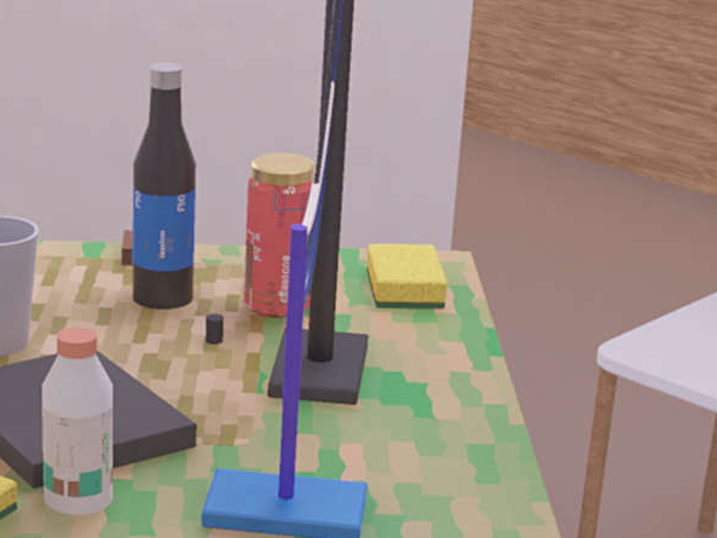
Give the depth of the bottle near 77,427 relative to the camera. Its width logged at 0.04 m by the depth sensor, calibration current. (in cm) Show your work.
True span ≈ 4.0 cm (as stated)
Edge pixels: (42, 421), (111, 421)
Span in pixels = 111 - 42 = 69 px
Focal length ≈ 1780 px
Distance = focal length · true span / span in pixels = 1780 · 4.0 / 69 = 103.2 cm
